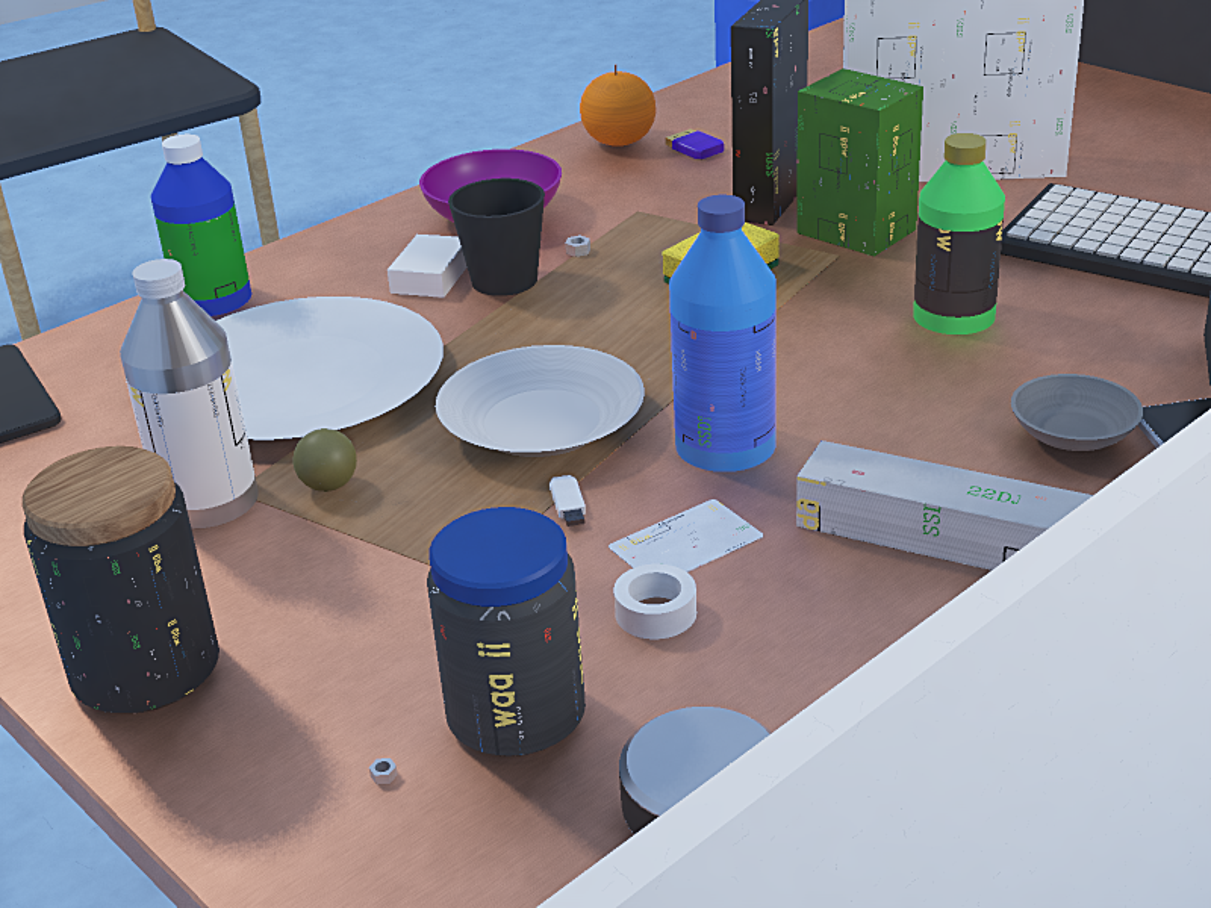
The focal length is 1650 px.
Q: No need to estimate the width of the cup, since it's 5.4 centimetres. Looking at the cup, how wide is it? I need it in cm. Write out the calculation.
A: Actual size = 5.4 cm (given)
So the width is 5.4 cm.
